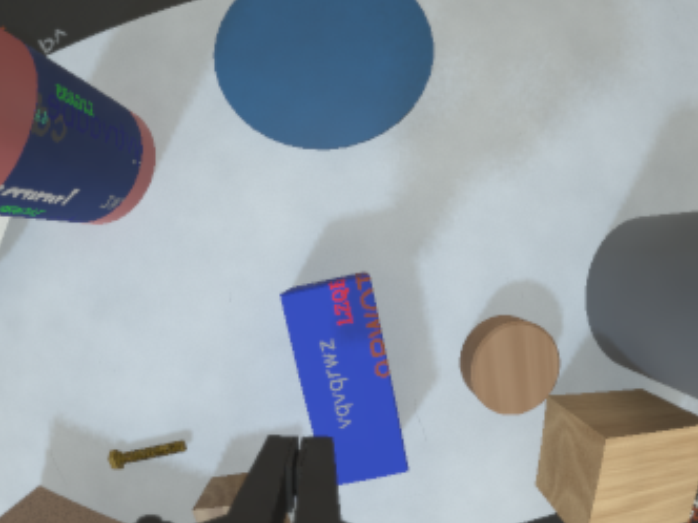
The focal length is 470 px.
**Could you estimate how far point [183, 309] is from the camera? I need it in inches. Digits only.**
7.8

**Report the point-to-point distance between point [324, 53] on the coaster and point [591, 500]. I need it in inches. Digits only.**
8.5

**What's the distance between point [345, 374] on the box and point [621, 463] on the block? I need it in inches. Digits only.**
4.4

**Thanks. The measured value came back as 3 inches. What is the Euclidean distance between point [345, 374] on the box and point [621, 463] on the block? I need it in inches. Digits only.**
3

